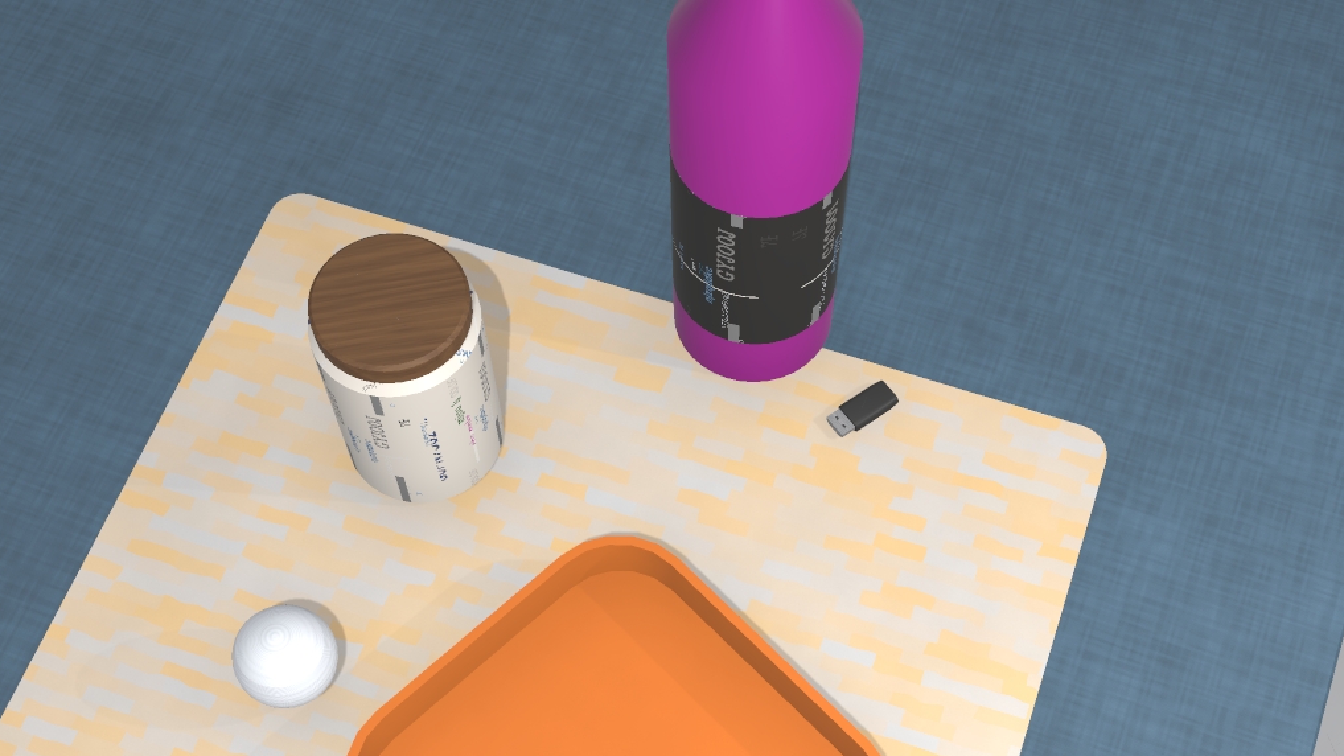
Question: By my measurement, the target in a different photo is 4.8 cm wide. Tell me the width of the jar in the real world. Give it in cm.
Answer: 8

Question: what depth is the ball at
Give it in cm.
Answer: 92.4

